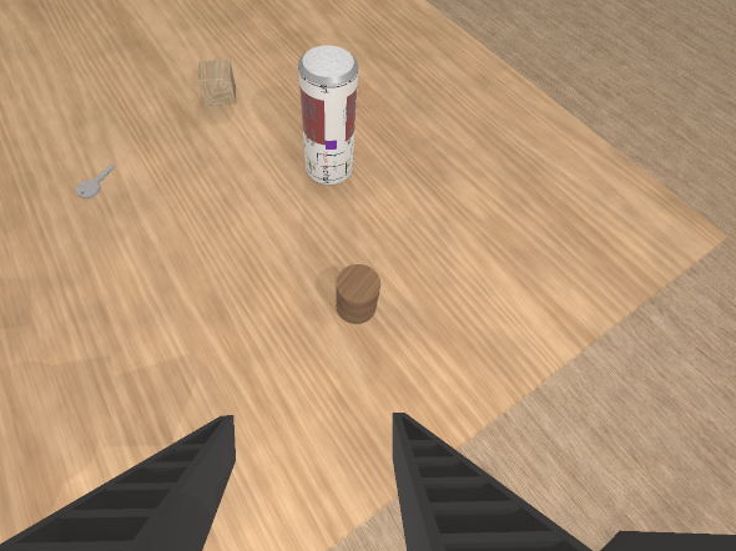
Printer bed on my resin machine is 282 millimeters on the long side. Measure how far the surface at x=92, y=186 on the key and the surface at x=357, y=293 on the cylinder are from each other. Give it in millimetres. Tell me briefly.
It's about 318 millimeters.

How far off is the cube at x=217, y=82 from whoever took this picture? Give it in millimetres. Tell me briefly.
I'd estimate 504 millimeters.

